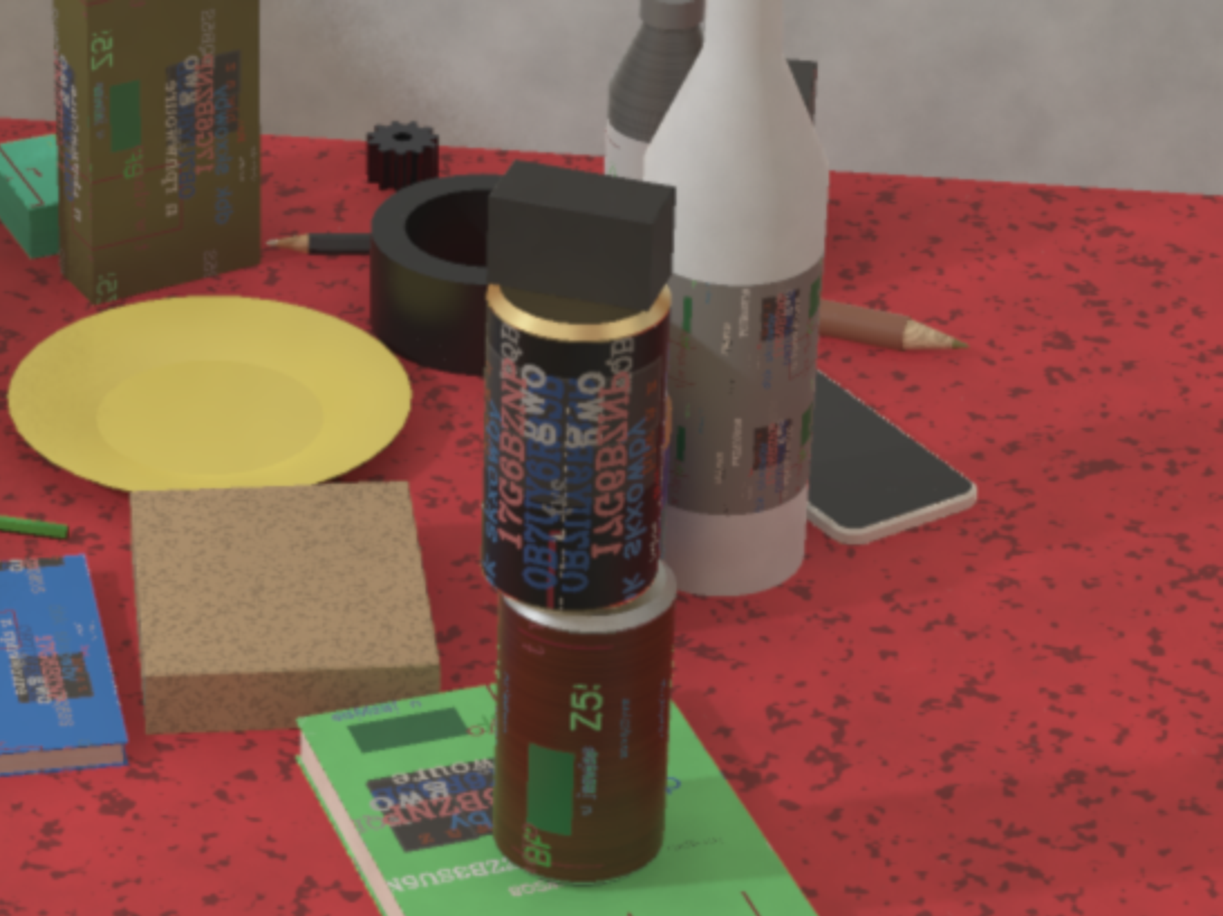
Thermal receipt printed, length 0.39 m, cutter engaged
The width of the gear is 0.03 m.
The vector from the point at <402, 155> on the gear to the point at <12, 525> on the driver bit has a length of 0.36 m.
